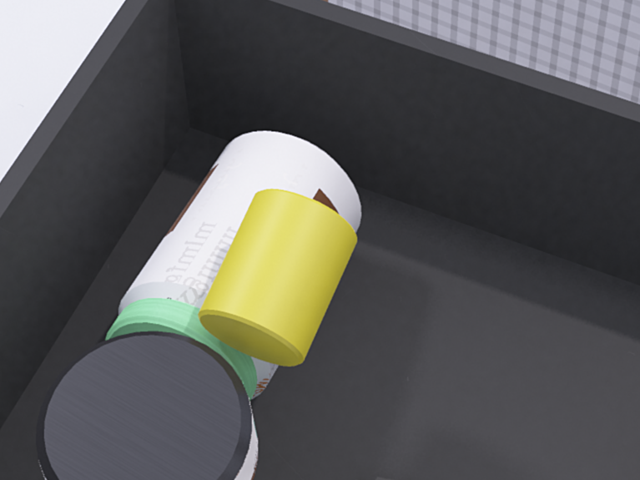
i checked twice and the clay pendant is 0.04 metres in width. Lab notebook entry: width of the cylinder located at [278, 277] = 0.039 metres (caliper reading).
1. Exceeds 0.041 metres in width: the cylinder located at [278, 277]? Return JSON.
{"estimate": false}
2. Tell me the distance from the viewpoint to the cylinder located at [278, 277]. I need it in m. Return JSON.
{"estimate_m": 0.644}
